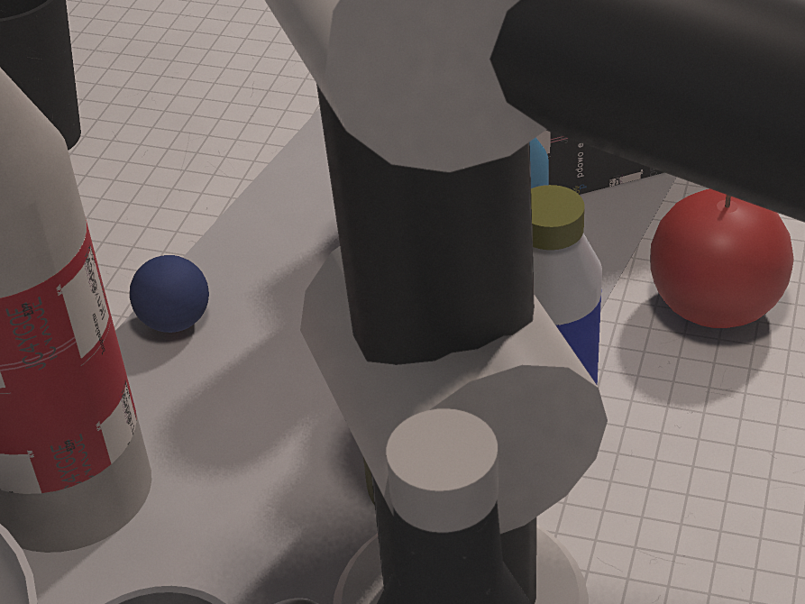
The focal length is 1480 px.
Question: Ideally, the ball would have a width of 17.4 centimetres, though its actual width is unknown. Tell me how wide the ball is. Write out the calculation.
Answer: Distance: about 74.9 cm
Edges: (130, 293), (208, 293)
Size in the image = 208 - 130 = 78 px
True size = distance * size in the image / focal length = 74.9 * 78 / 1480 = 3.9 cm
